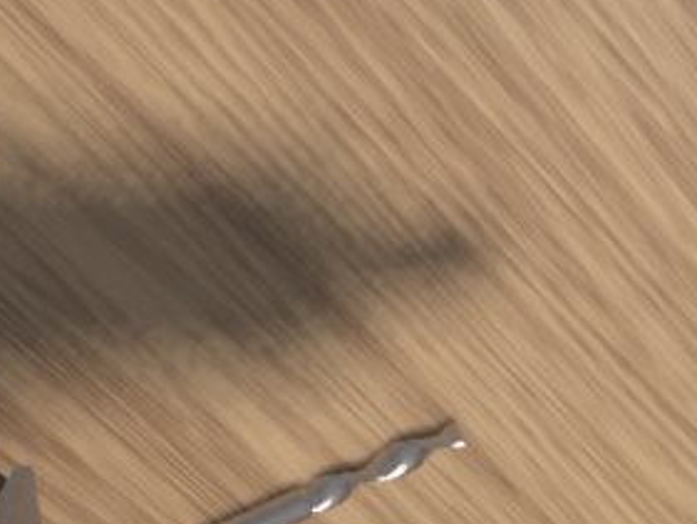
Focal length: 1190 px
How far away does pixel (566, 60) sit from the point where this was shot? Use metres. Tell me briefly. Somewhere near 0.229 metres.
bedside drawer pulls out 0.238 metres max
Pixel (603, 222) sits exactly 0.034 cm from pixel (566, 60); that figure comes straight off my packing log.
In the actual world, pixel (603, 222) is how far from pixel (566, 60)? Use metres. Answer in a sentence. That 0.034 cm doesn't fit this picture. I'd estimate 0.034 metres.
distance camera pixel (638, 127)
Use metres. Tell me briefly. Roughly 0.234 metres from the viewpoint.
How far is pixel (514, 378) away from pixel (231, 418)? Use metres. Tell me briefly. Somewhere around 0.063 metres.
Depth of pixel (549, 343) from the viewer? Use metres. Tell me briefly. Close to 0.253 metres.
